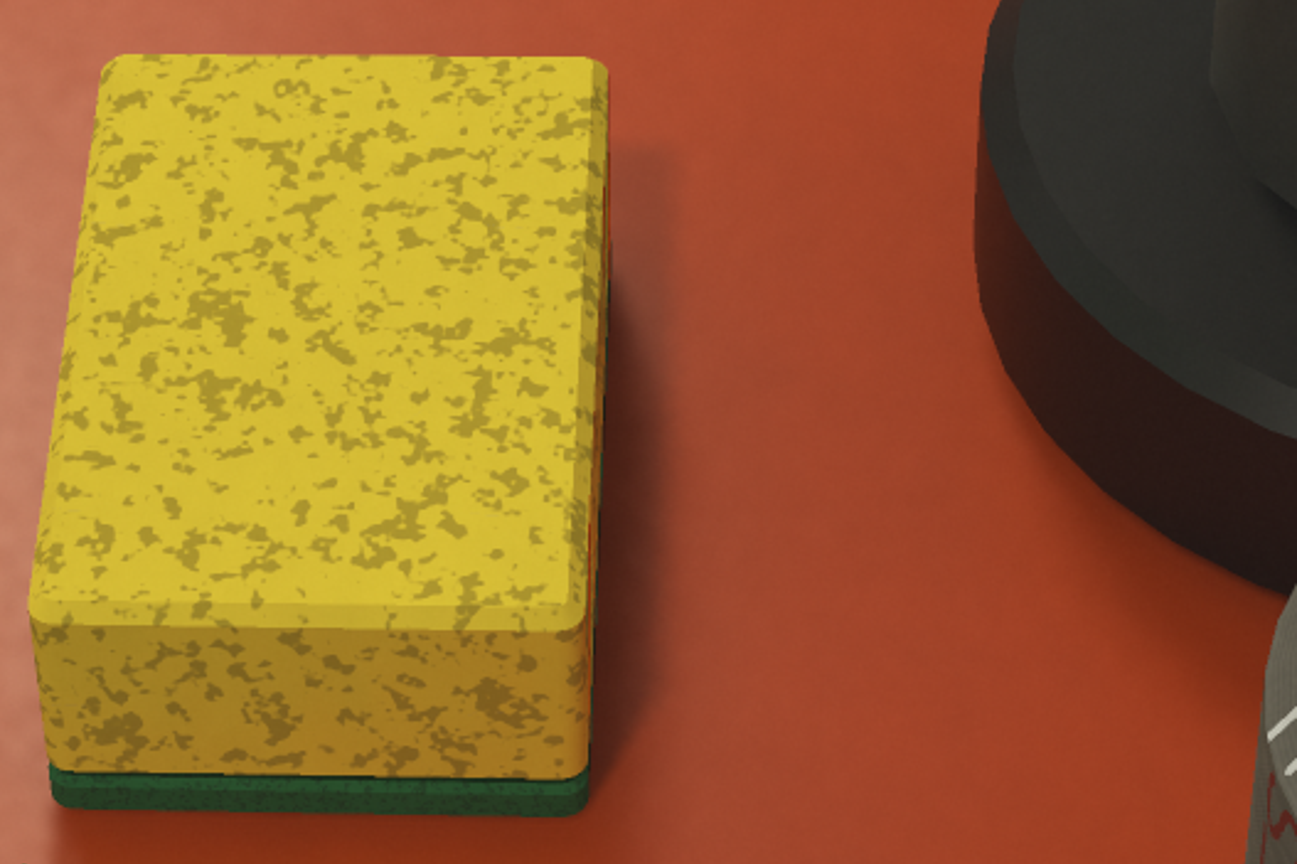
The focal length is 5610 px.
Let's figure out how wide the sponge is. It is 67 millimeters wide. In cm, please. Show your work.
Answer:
True span ≈ 6.7 cm (as stated)
There's nothing to calculate: the width is 6.7 cm.
